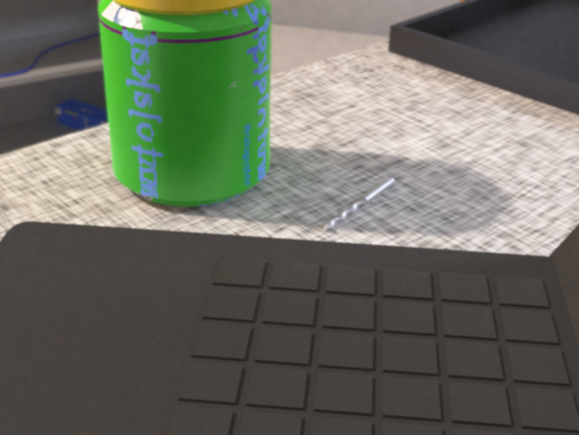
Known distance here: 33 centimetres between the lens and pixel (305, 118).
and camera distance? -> 33 centimetres
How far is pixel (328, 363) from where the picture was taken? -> around 19.4 centimetres
